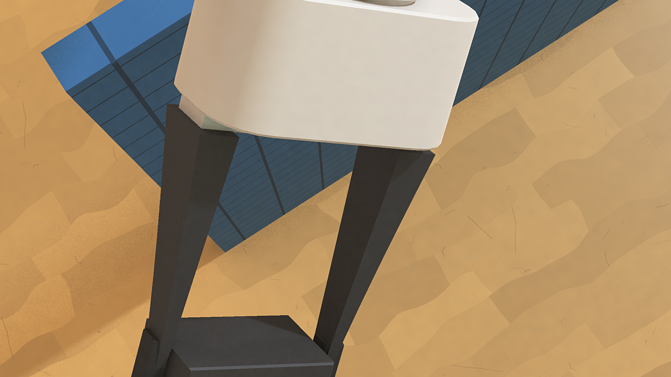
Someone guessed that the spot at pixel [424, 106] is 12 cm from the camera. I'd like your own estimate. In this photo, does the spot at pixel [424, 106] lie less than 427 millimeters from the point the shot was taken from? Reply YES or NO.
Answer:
NO
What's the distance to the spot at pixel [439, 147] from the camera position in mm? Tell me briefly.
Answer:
1836 millimeters or so.
